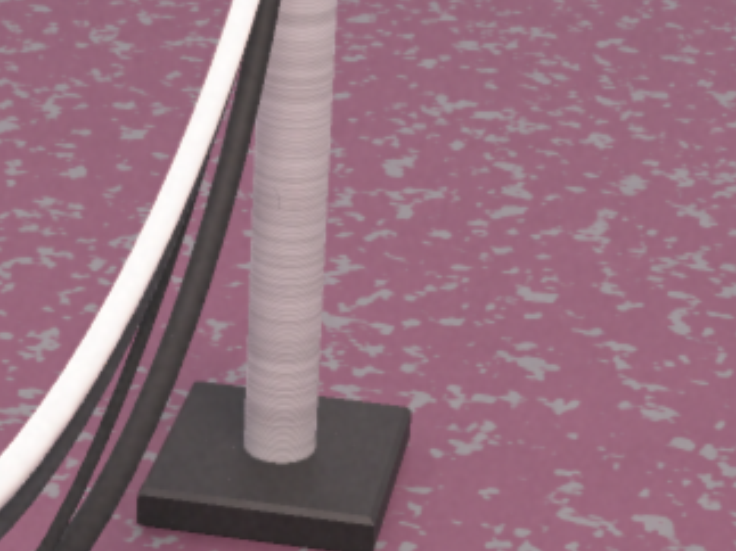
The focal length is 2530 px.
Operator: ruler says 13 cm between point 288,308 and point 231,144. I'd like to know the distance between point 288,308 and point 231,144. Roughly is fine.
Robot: 13 cm
